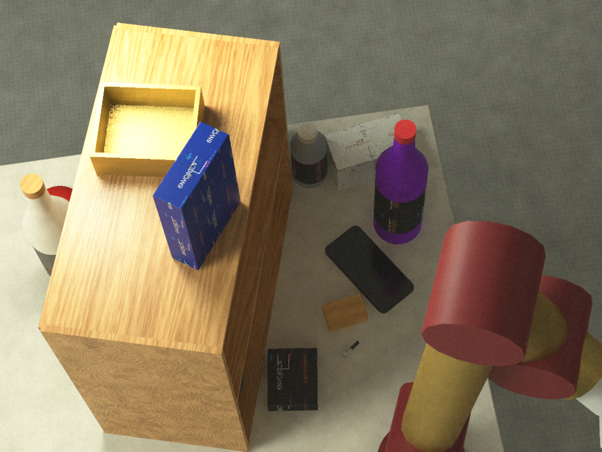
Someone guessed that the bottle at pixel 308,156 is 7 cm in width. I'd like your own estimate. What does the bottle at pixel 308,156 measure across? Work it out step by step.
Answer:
Depth ~ 195.3 cm
Edge pixels: (291, 156), (326, 154)
Apparent span = sqrt((326 - 291)**2 + (156 - 154)**2) = 35 px
Focal length ~ 1280 px
Physical span = depth * apparent span / focal length = 195.3 * 35 / 1280 = 5.3 cm
